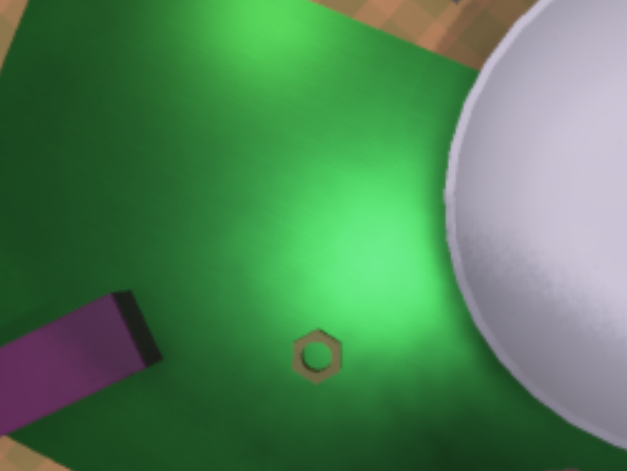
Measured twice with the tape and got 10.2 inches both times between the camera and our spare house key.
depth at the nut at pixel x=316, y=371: 12.2 inches
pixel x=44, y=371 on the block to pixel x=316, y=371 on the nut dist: 4.4 inches
